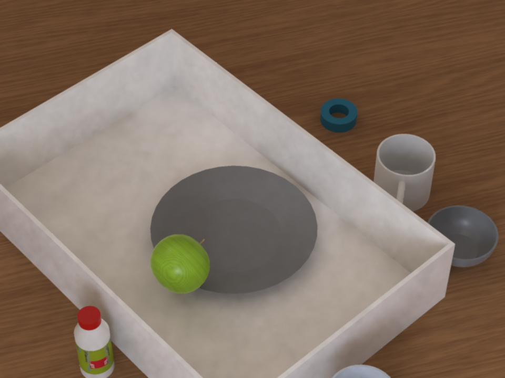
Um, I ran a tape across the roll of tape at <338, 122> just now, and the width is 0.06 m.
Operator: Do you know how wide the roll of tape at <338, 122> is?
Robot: 0.06 m.
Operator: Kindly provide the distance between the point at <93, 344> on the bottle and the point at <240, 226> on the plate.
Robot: Around 0.35 m.
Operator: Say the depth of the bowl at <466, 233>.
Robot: Around 1.89 m.
